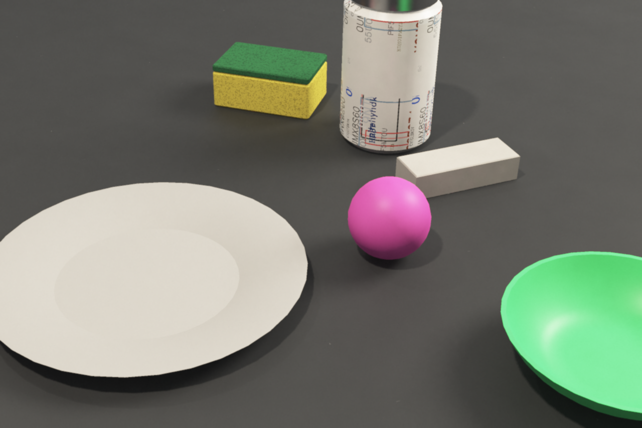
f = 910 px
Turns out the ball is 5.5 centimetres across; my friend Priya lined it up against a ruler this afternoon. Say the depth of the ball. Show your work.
Real size = 5.5 cm (from the question)
Edge pixels: (348, 218), (431, 218)
Apparent size = 431 − 348 = 83 px
Depth = focal length × real size / apparent size = 910 × 5.5 / 83 = 60.3 cm
